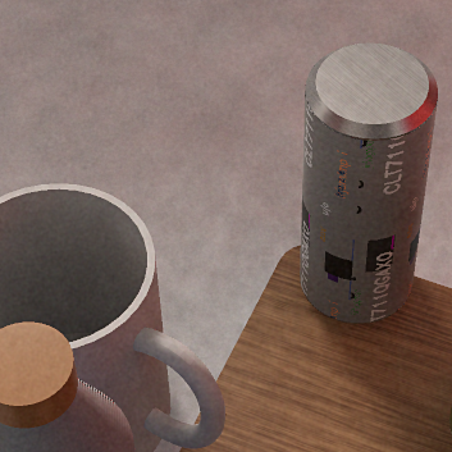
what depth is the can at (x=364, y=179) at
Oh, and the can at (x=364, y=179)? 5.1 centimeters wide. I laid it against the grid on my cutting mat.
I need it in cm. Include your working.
Physical size = 5.1 cm (from the question)
Opposite edges: (303, 181), (426, 185)
Size in the image = sqrt((426 - 303)^2 + (185 - 181)^2) = 123 px
Focal length ≈ 1400 px
Depth = focal length * physical size / size in the image = 1400 * 5.1 / 123 = 58.0 cm
